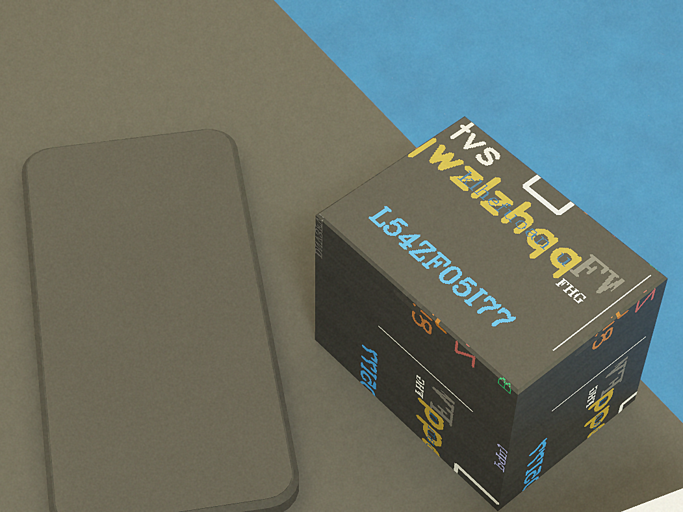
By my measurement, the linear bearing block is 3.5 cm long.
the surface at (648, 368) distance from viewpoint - 143.1 cm
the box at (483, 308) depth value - 43.9 cm
